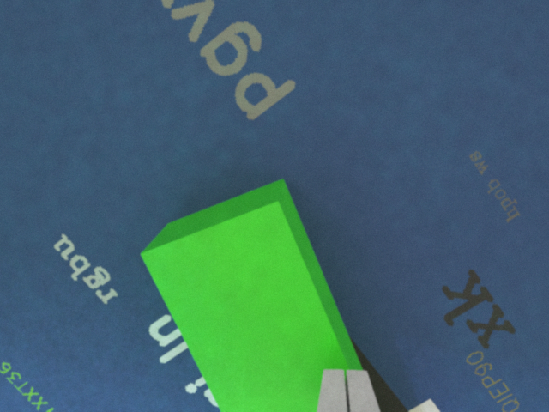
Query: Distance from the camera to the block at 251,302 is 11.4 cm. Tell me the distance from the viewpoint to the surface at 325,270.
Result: Depth: 13.5 cm.
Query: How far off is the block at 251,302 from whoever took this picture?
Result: The depth is 11.4 cm.
